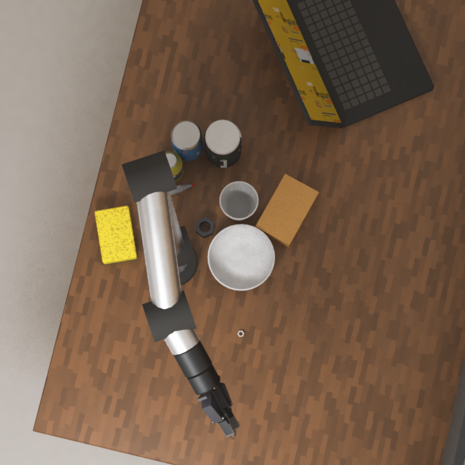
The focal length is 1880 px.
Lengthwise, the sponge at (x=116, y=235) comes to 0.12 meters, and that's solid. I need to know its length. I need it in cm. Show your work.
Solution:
True size ≈ 12.0 cm (as stated)
No estimate is needed, so the answer is 12.0 cm.
